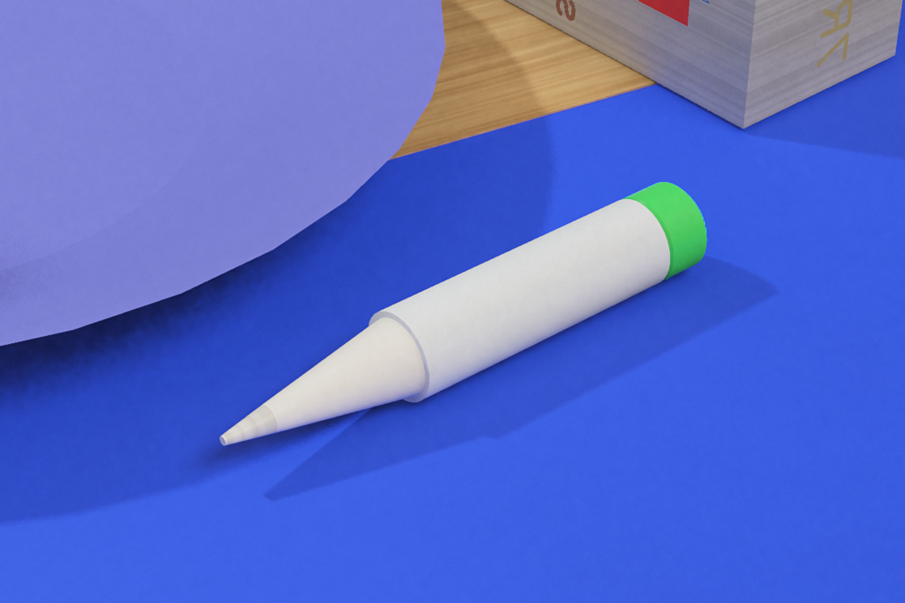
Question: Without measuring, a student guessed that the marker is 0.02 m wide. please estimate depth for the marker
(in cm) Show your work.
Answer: True size ≈ 1.7 cm
Opposite edges: (439, 283), (482, 369)
Size in pixels = sqrt((482 - 439)^2 + (369 - 283)^2) = 96 px
Focal length ≈ 2370 px
Distance = focal length * true size / size in pixels = 2370 * 1.7 / 96 = 42.0 cm
